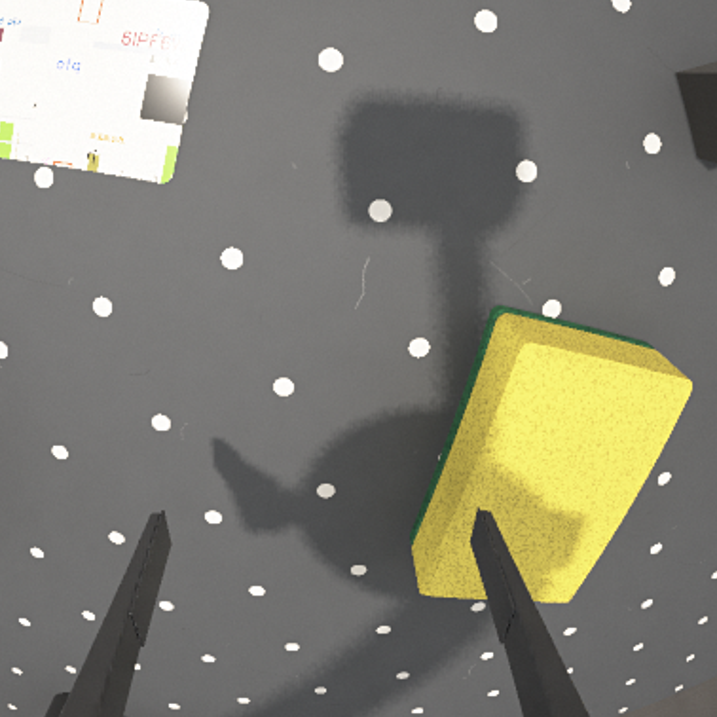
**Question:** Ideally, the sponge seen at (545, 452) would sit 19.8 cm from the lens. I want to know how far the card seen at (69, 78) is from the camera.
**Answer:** Roughly 13 cm.

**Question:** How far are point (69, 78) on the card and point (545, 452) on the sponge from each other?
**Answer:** Roughly 17.8 cm.

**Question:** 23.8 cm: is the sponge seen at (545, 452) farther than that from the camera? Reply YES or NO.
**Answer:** NO.

